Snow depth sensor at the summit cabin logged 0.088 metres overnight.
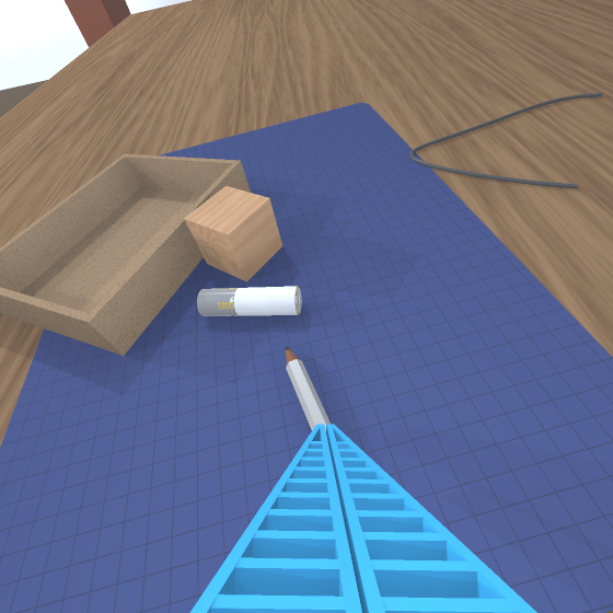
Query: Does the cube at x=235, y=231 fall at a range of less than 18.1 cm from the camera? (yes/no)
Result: No.
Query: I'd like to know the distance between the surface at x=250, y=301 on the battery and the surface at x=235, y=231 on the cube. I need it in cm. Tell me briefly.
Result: Just about 4.7 cm.
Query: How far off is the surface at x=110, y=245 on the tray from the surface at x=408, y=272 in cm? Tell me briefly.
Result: Just about 25.2 cm.
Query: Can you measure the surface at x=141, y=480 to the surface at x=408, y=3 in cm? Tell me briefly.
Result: ~91.6 cm
